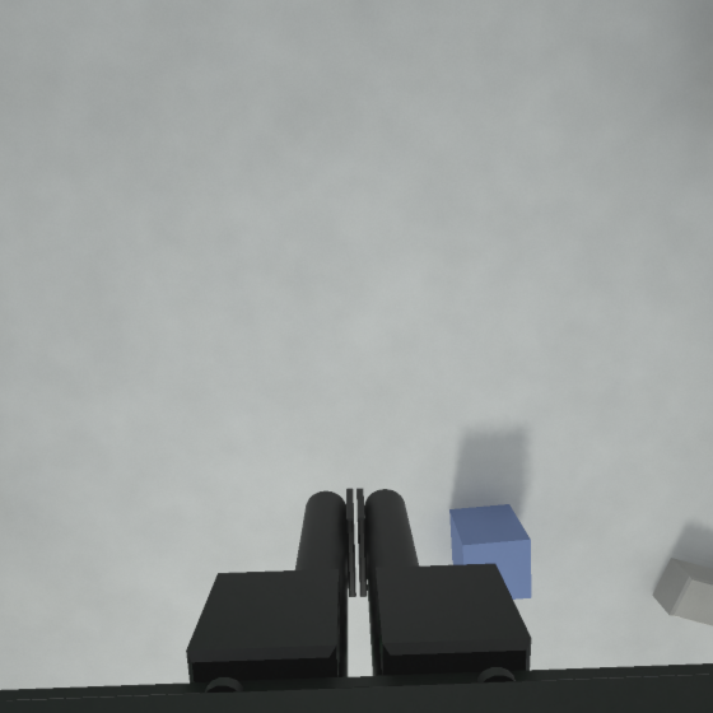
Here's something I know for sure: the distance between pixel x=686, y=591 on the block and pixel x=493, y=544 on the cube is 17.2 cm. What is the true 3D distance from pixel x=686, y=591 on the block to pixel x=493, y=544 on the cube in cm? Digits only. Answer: 17.2
